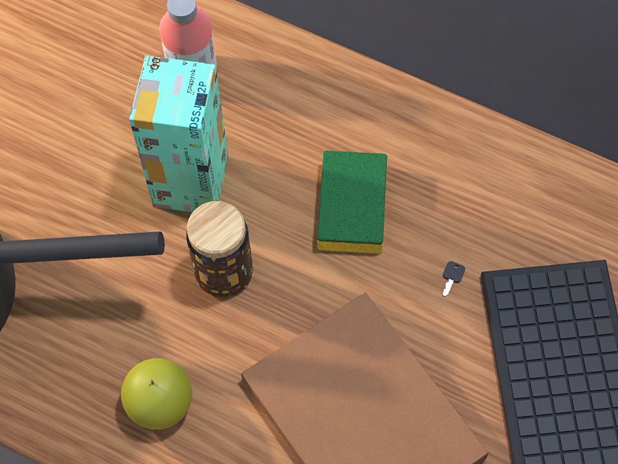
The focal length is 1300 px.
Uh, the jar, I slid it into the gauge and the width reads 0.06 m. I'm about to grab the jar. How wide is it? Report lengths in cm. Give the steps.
Actual span = 6.0 cm (from the question)
Answer: 6.0 cm
